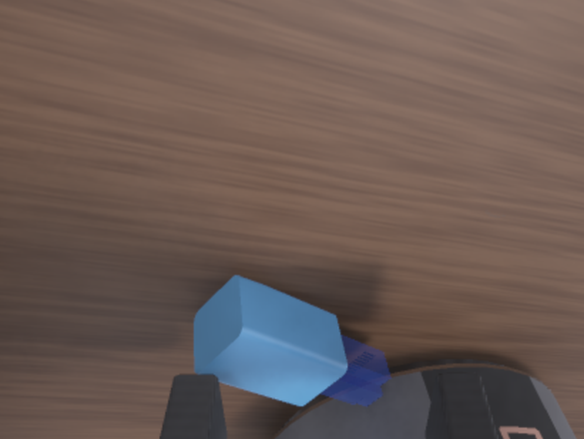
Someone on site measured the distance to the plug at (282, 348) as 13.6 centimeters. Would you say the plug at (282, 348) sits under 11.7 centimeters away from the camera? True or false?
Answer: False.
